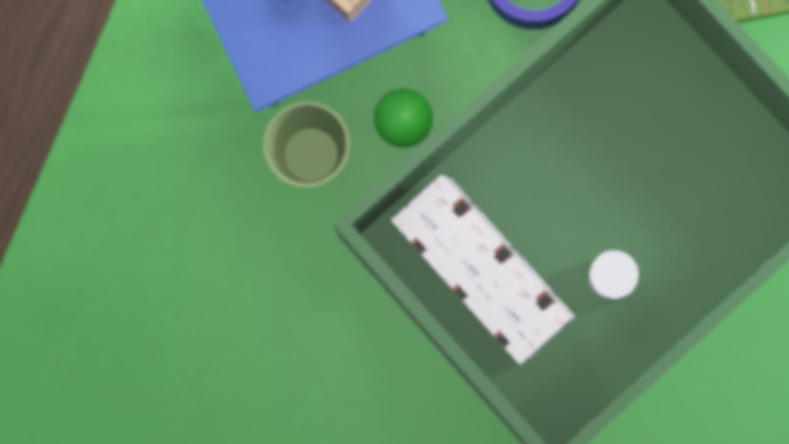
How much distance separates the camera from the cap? Its depth is about 2.4 m.
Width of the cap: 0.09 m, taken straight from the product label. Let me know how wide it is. 0.09 m, as you mentioned.
